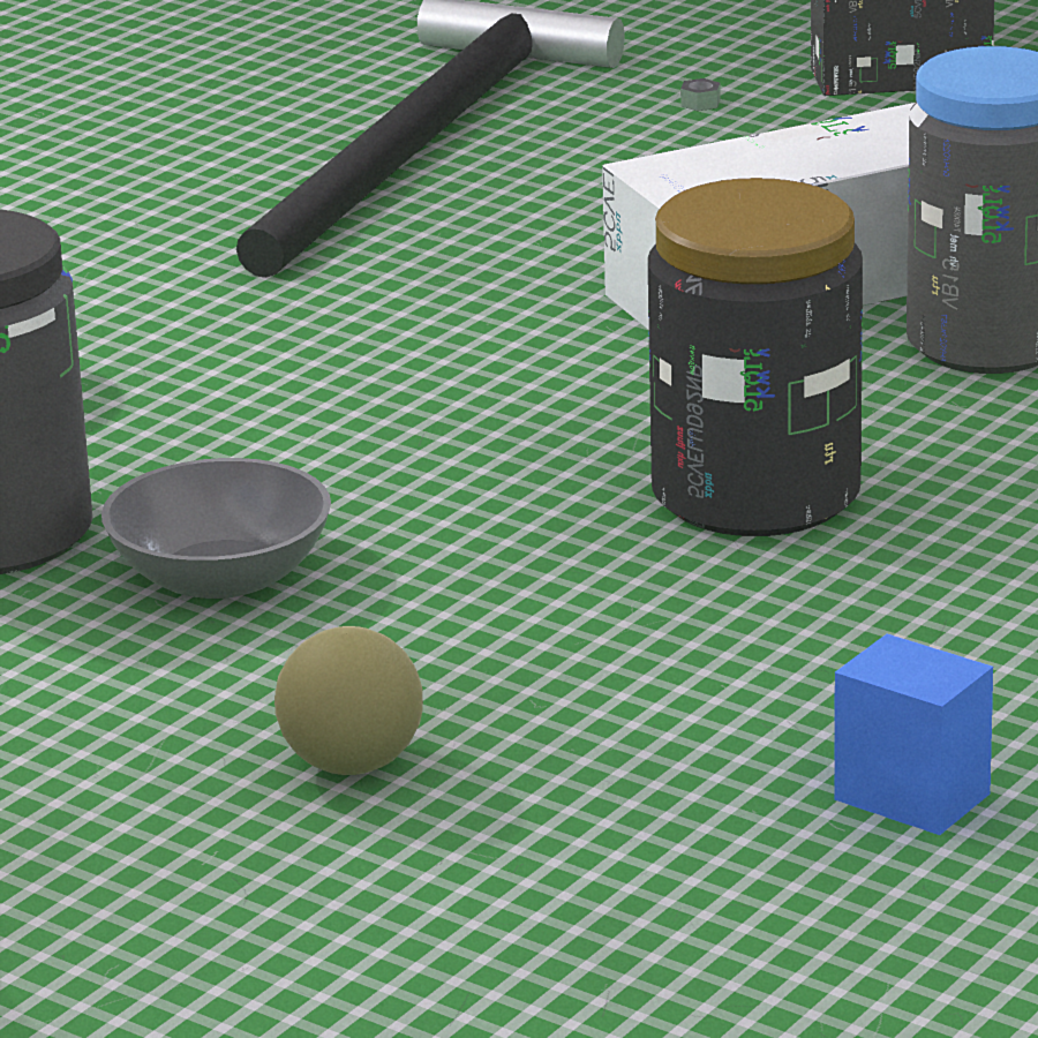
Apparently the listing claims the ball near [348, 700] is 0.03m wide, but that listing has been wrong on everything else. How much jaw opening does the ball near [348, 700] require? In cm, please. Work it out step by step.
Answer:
Distance from the camera ≈ 151.4 cm
Endpoints: (296, 648), (400, 752)
Size in pixels = √((400 − 296)² + (752 − 648)²) = 147 px
Focal length ≈ 4110 px
Physical size = distance from the camera × size in pixels / focal length = 151.4 × 147 / 4110 = 5.4 cm
